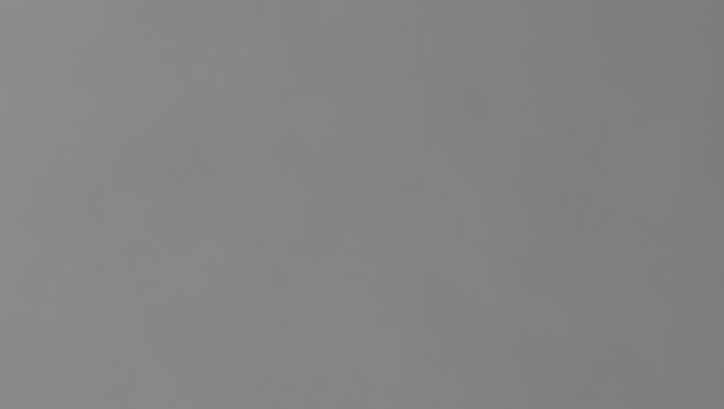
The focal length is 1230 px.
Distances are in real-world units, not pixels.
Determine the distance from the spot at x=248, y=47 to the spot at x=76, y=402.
138 mm
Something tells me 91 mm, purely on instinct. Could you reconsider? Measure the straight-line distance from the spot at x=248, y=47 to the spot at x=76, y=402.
138 mm
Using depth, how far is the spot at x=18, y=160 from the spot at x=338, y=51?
123 mm
